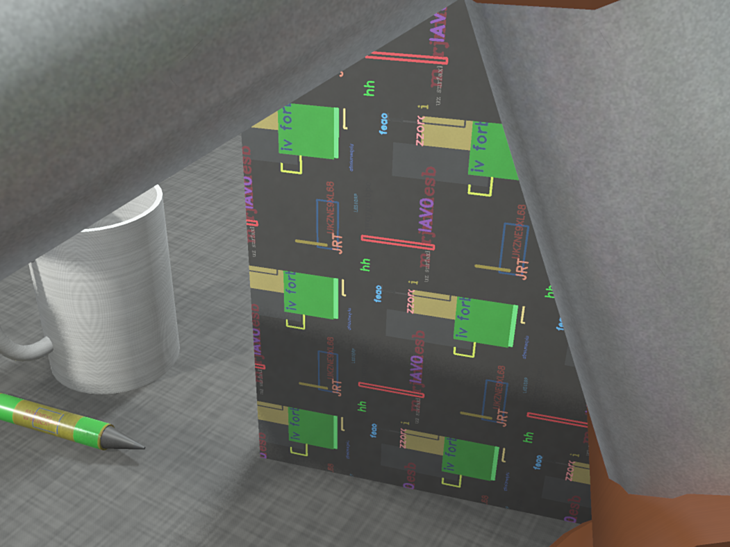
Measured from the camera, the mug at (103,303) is 19.2 inches away.
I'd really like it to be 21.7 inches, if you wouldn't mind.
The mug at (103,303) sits 19.2 inches from the camera.
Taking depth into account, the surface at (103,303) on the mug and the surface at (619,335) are 13.1 inches apart.
